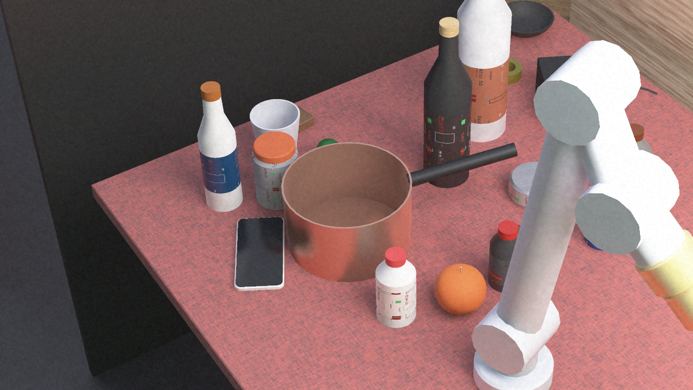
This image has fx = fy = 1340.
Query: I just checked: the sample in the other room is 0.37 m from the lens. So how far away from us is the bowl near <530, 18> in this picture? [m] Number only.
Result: 2.55
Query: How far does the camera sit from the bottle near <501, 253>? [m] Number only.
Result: 1.97
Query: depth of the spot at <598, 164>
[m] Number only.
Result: 1.5
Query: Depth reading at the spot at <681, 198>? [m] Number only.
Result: 2.16
